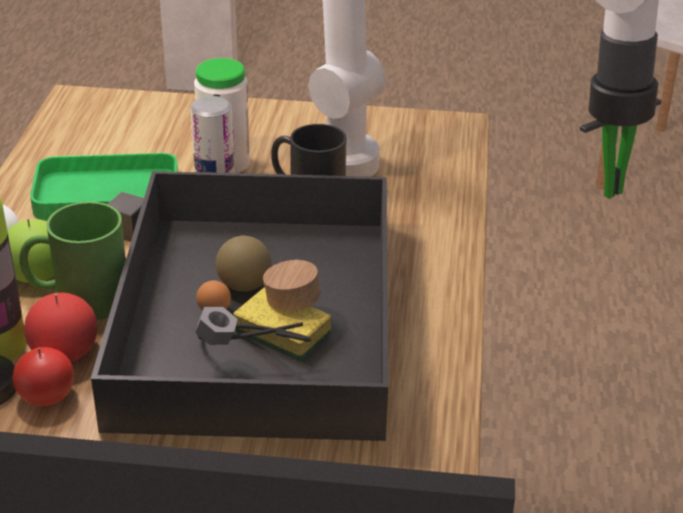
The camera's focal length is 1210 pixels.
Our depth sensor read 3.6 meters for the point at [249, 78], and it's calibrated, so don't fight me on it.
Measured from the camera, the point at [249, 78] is 3.6 meters away.
